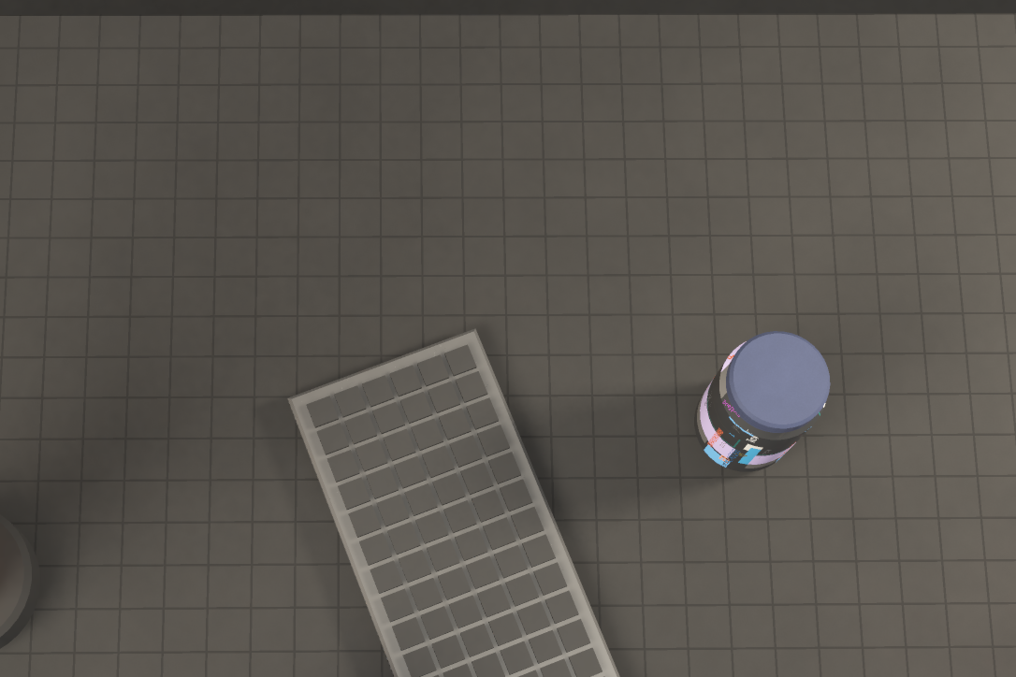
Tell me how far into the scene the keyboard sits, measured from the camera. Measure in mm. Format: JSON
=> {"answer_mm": 1093}
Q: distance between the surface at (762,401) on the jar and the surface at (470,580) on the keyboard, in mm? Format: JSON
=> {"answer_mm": 215}
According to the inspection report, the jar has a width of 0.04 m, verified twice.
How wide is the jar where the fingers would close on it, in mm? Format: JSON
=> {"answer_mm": 40}
